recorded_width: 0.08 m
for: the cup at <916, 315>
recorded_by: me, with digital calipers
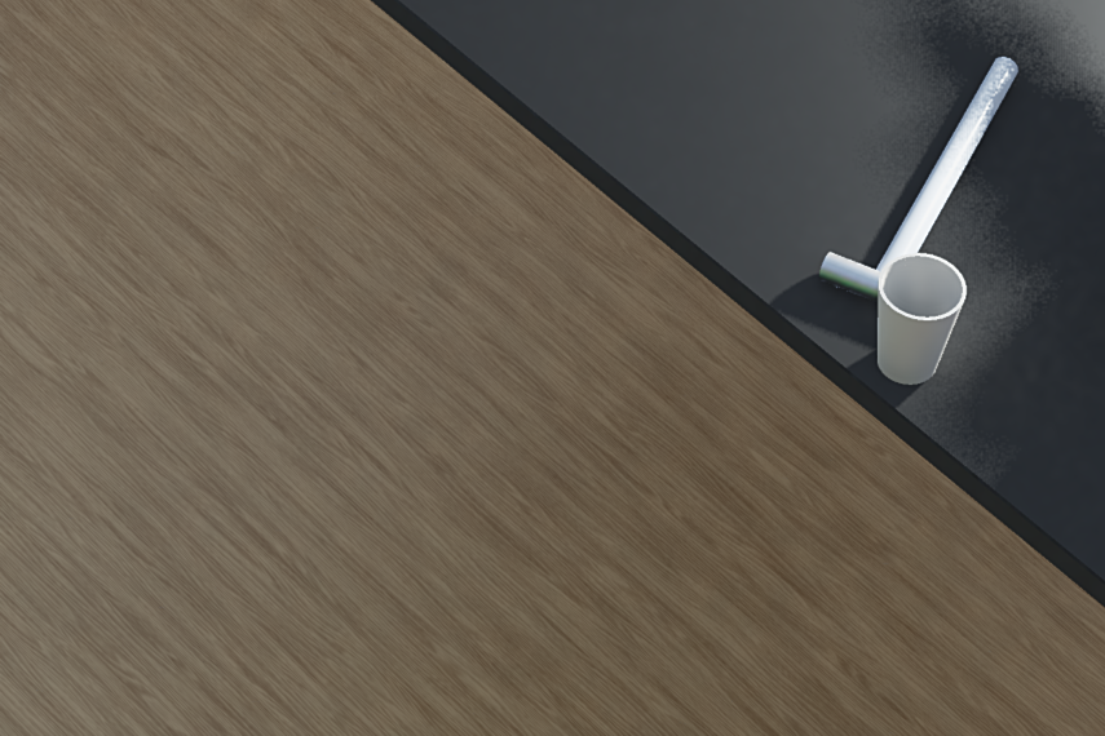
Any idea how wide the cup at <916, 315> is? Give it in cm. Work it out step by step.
True size ≈ 8.0 cm (given)
So the width is 8.0 cm.
